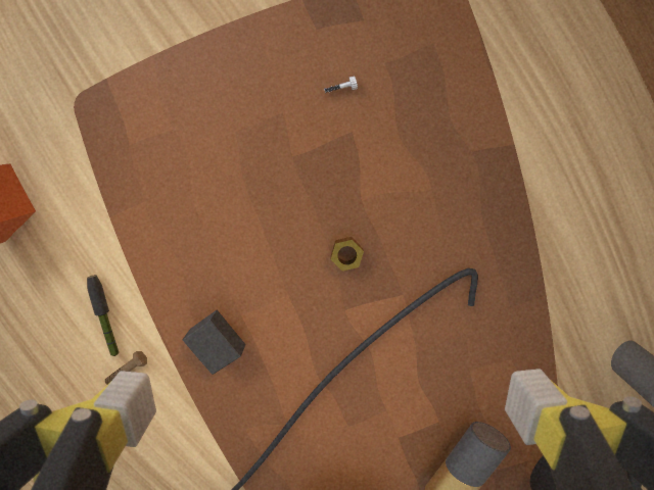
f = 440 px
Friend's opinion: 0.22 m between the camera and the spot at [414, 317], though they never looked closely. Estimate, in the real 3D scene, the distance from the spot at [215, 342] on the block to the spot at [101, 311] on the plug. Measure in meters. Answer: 0.078 m
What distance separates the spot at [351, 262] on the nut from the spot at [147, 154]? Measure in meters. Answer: 0.132 m
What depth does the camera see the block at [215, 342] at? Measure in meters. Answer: 0.241 m
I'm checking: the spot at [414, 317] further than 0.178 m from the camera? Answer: yes
